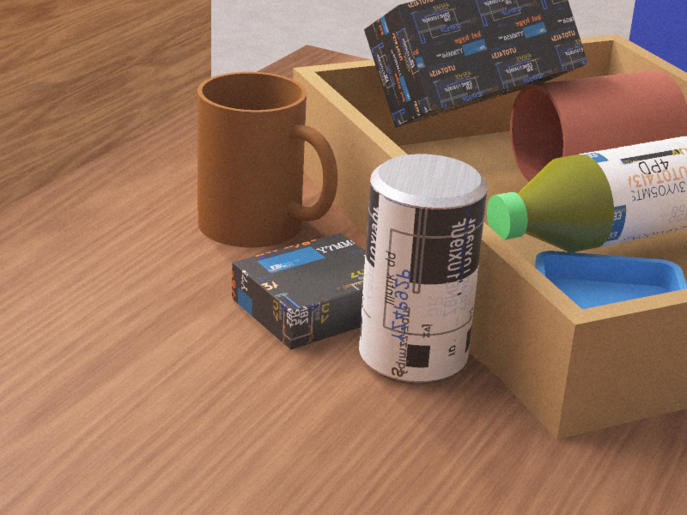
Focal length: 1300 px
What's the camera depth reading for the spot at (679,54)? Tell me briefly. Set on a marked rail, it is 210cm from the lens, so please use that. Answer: The camera is separated from the spot at (679,54) by 210cm.
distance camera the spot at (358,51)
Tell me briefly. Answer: Measured from the camera, the spot at (358,51) is 284.5cm away.
